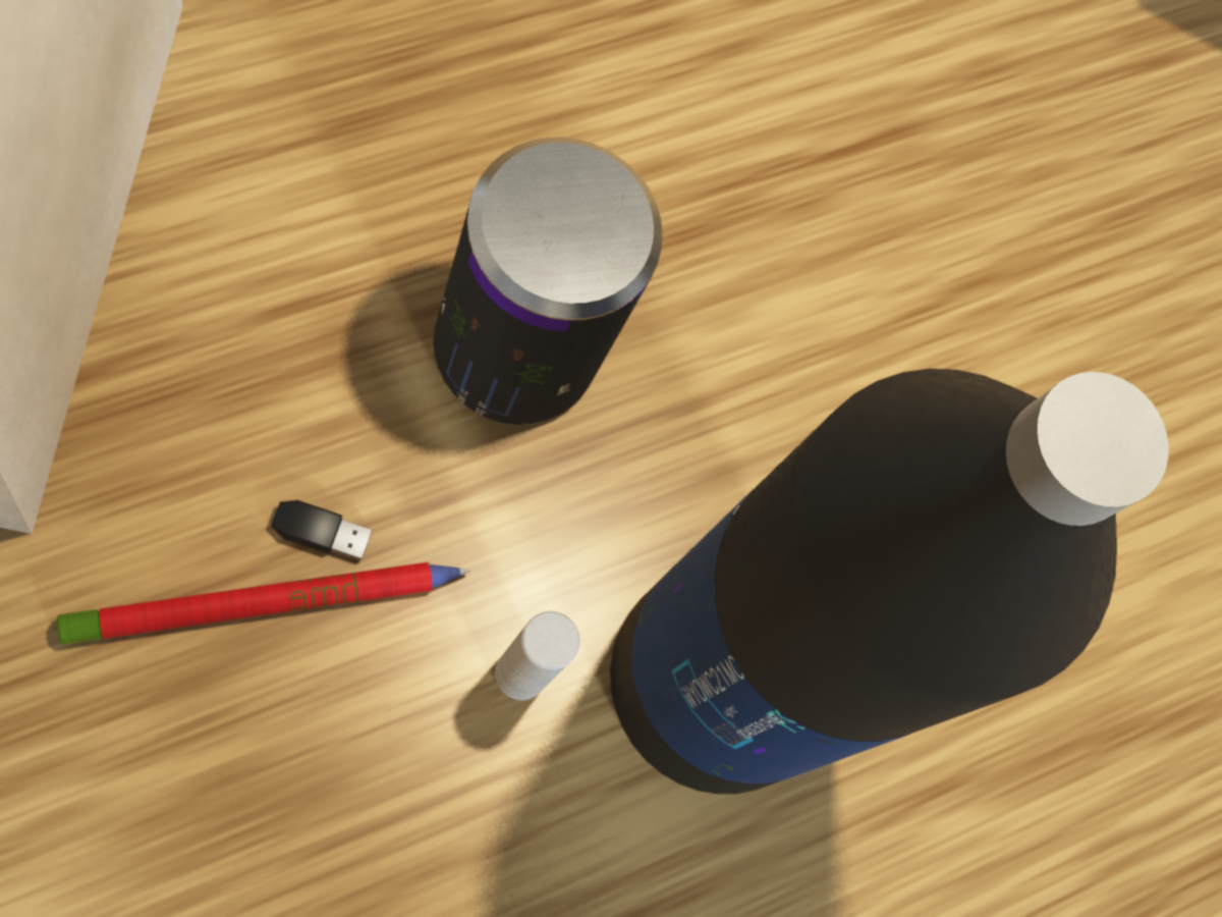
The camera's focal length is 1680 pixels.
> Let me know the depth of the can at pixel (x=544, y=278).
~548 mm.
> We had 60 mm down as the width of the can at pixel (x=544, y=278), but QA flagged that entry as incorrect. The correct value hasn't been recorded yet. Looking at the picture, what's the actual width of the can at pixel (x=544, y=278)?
~65 mm.
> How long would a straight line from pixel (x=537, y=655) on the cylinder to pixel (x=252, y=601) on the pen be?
~115 mm.
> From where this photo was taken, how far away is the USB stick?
~625 mm.
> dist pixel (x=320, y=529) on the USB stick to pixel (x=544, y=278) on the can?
~144 mm.
